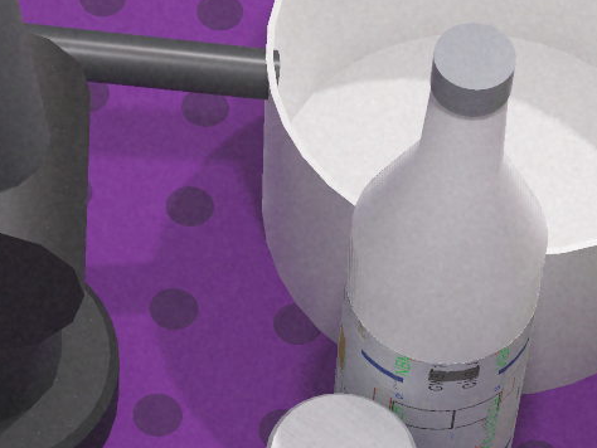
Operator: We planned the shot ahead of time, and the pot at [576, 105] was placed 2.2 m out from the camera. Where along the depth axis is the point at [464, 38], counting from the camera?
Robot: 1.8 m
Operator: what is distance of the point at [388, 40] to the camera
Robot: 2.2 m
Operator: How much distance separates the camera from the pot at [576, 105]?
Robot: 2.2 m
